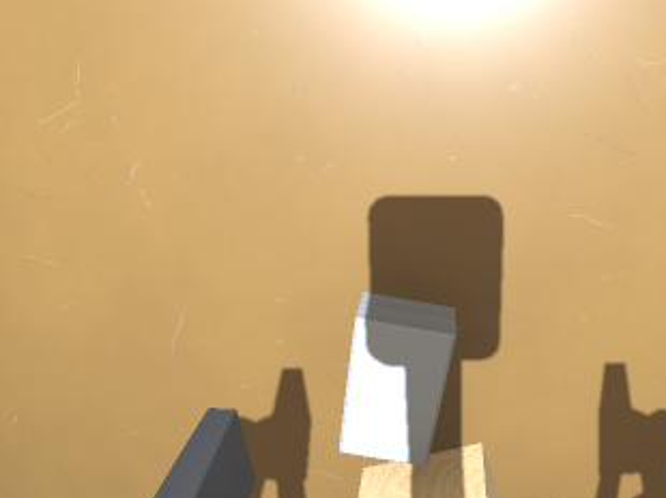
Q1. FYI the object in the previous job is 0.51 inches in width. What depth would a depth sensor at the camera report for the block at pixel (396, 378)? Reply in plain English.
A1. Close to 8 inches.

